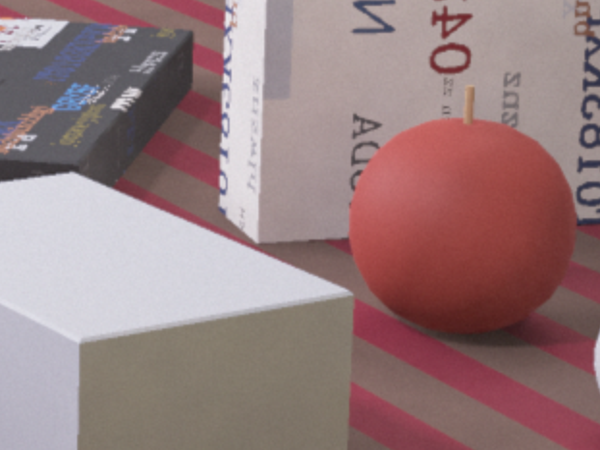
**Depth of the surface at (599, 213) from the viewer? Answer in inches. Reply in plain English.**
Around 37 inches.

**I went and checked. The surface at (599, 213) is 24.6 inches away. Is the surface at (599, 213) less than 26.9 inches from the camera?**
Yes.

